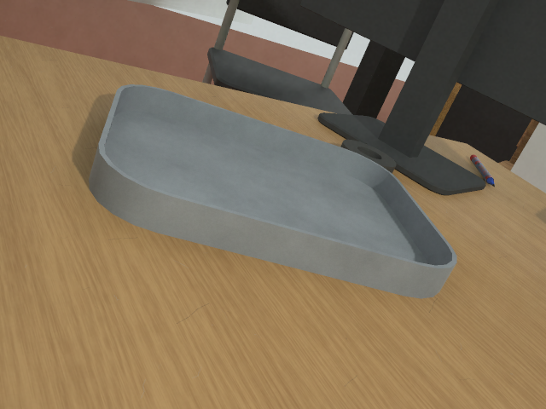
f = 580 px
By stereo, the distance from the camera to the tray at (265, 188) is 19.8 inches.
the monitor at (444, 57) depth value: 28.8 inches
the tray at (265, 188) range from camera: 19.8 inches
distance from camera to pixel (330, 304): 14.8 inches
